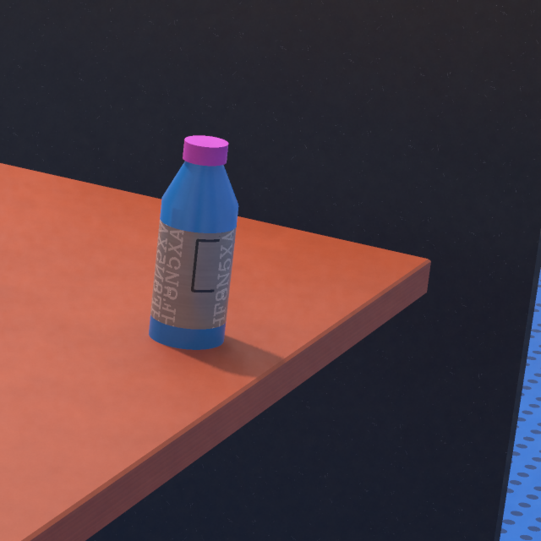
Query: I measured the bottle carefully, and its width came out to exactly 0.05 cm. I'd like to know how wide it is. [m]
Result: 0.05 cm can't be right. It looks like about 0.05 metres.
